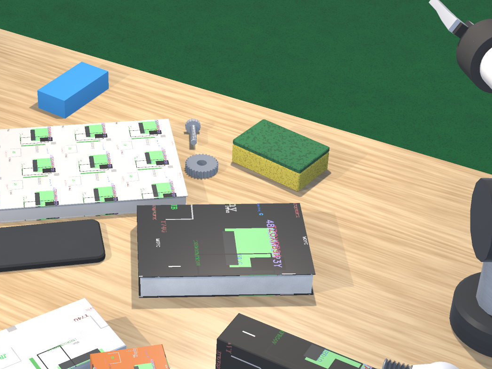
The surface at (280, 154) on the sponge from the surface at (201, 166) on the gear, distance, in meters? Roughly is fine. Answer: About 0.1 m, straight-line.
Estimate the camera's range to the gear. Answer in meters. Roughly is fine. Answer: Estimated at 1.4 m.
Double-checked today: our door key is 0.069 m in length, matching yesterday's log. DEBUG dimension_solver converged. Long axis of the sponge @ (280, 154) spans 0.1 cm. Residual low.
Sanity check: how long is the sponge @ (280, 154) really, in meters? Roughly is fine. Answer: I think there's been a mix-up: it looks like 0.1 m, not 0.1 cm.
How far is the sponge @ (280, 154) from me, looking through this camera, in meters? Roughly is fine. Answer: I'd say 1.4 m.
